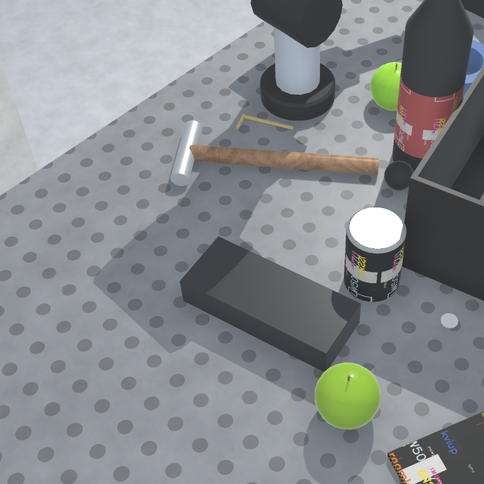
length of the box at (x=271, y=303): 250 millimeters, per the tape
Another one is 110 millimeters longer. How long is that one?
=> 360 millimeters
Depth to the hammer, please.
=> About 1448 millimeters
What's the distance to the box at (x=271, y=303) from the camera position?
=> About 1231 millimeters
